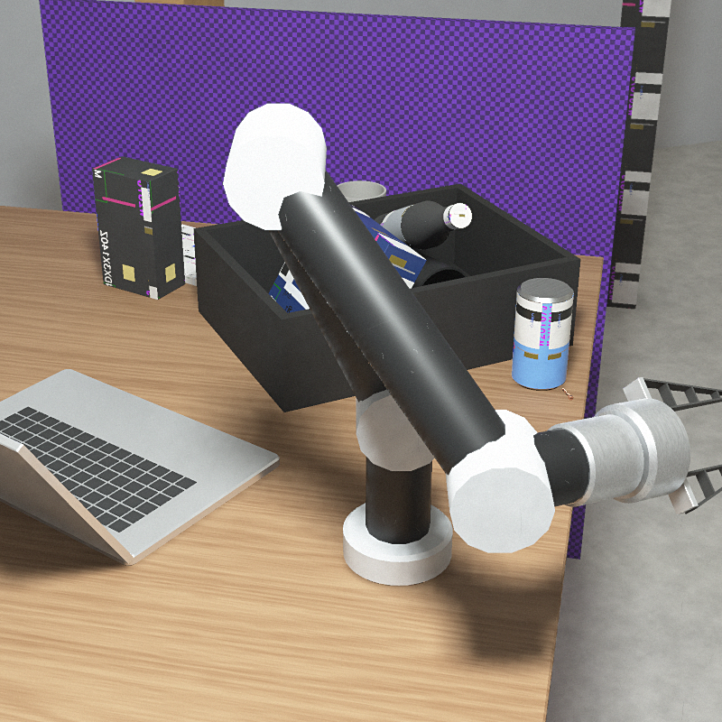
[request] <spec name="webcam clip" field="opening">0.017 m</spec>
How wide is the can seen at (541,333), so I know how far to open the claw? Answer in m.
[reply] Approx. 0.06 m.
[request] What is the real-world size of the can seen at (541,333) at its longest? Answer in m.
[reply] Approx. 0.13 m.
